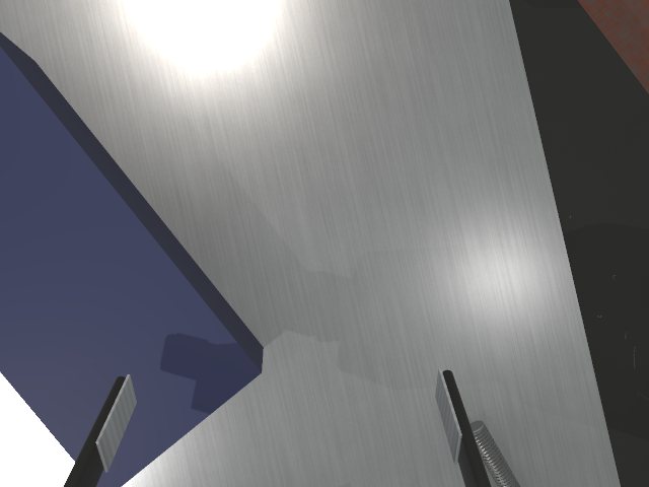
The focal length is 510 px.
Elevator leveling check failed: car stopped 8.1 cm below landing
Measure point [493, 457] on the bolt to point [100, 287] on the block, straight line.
~15.6 cm
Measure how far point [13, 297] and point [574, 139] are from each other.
~21.7 cm
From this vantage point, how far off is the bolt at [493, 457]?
~19.7 cm
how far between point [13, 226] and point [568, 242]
~20.5 cm
